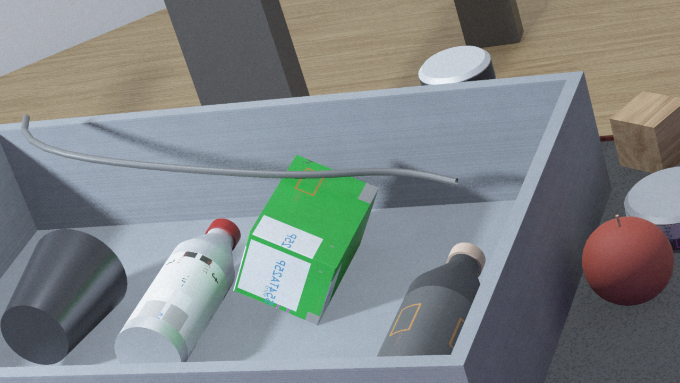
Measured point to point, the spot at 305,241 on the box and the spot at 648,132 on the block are 0.32m apart.
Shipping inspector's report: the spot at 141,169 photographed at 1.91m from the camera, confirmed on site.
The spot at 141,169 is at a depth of 1.91m.
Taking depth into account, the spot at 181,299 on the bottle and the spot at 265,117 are 0.23m apart.
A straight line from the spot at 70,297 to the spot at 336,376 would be 0.4m long.
